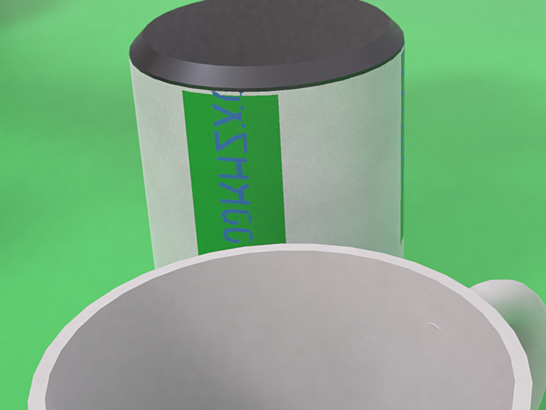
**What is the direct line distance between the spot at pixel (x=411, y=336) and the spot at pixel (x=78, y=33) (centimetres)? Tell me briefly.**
About 47 cm.

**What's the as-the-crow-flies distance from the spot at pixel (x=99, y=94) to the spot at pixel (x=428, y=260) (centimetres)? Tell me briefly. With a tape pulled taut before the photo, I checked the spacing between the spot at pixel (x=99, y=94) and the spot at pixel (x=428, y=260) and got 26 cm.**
I get 26 cm.

